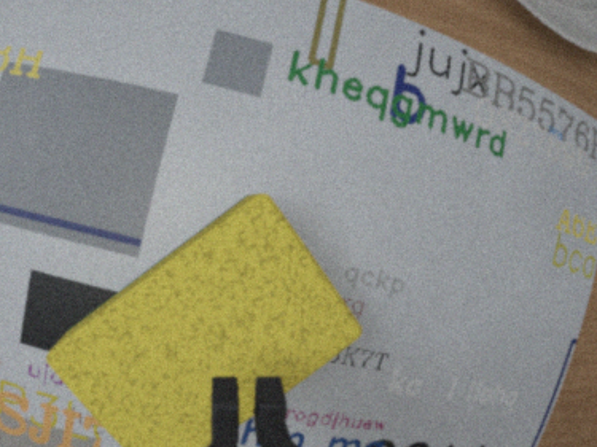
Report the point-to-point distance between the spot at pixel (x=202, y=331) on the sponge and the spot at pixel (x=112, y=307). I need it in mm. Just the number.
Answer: 36
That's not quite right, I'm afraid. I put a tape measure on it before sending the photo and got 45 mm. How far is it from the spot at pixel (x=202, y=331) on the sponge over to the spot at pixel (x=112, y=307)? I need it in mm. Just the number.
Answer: 45
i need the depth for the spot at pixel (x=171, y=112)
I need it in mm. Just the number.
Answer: 243
